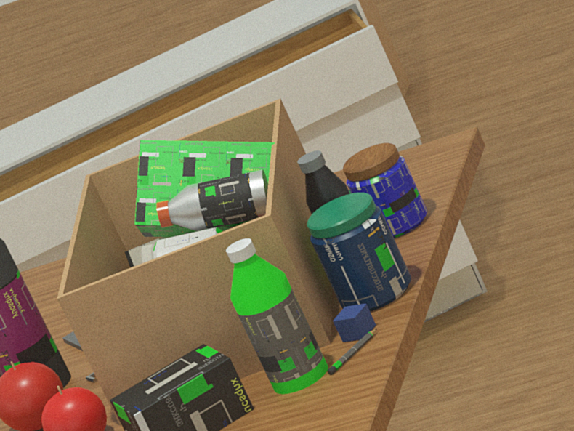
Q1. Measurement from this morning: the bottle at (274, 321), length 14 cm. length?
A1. 14 cm

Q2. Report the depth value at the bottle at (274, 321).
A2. 282 cm

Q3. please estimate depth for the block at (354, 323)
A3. 288 cm

